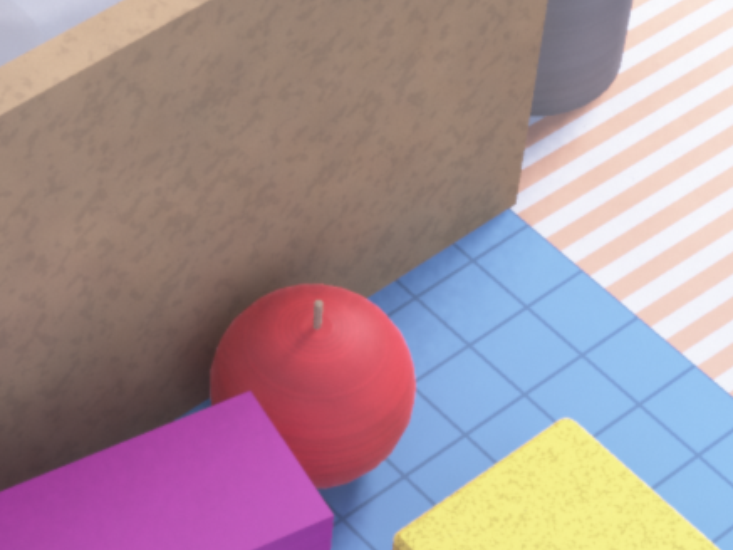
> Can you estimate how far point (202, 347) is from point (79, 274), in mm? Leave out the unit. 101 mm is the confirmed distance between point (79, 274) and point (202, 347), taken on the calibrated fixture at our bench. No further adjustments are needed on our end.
101
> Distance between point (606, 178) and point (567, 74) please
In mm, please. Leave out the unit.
47
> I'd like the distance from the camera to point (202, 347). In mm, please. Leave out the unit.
1013
